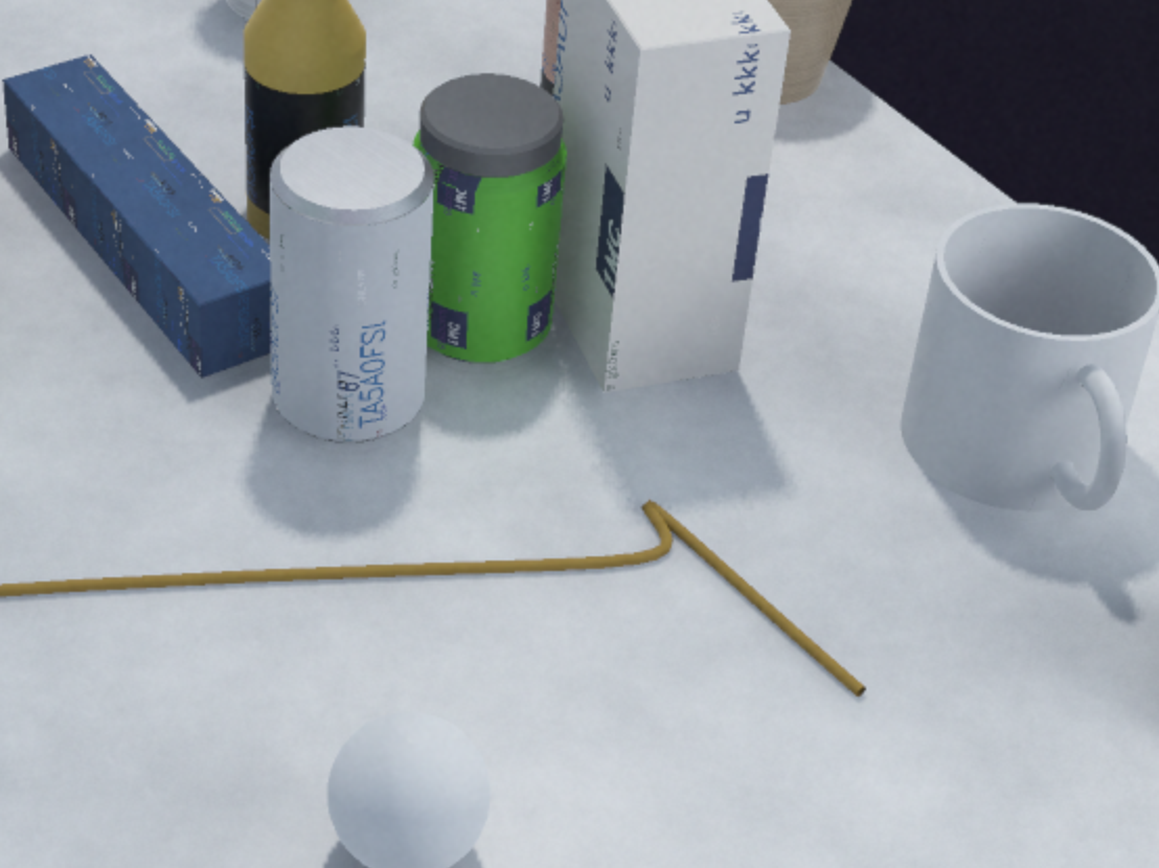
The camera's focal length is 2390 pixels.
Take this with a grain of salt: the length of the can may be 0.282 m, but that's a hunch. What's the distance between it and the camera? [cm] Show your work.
Real size ~ 13.2 cm
Opposite edges: (351, 128), (351, 442)
Apparent size = 442 - 128 = 314 px
Depth = focal length * real size / apparent size = 2390 * 13.2 / 314 = 100.5 cm
